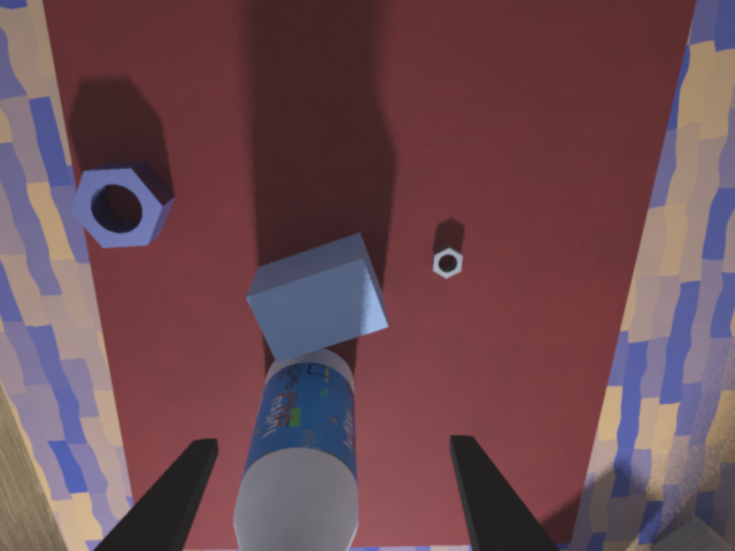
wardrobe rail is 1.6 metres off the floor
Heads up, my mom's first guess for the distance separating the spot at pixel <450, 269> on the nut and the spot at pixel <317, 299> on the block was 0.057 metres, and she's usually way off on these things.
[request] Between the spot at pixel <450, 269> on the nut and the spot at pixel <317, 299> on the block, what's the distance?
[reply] Approx. 0.067 metres.
